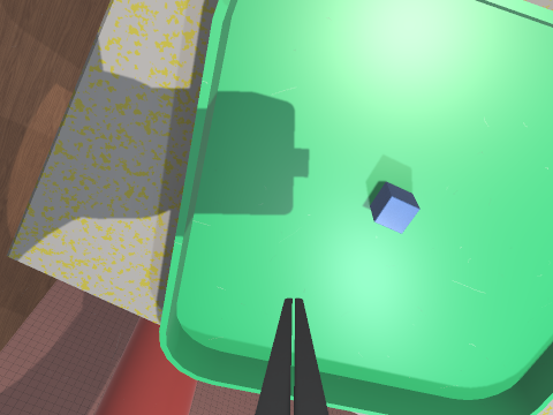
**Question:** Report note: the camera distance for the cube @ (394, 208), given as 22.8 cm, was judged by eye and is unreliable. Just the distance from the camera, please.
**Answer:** 22.9 cm.

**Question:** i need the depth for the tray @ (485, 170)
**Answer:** 23.4 cm.

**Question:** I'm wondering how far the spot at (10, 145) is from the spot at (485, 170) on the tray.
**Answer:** 111.2 cm.

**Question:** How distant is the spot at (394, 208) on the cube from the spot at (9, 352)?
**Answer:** 58.7 cm.

